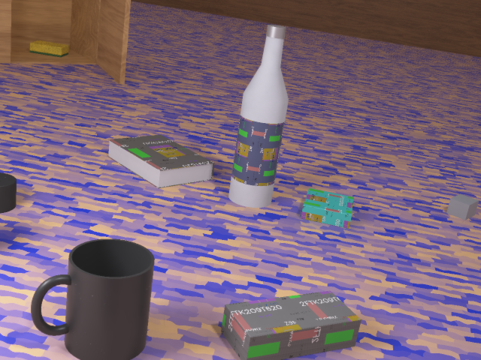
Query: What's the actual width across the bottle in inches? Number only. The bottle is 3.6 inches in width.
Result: 3.6
